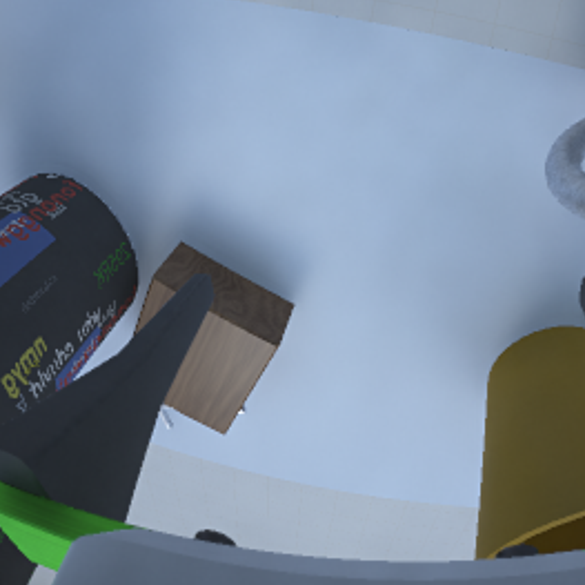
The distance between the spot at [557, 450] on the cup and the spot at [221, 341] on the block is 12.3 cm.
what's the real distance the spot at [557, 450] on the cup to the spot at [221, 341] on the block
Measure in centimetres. 12.3 cm
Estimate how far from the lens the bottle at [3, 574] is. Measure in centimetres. approx. 42.9 cm
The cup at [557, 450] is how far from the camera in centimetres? approx. 14.1 cm
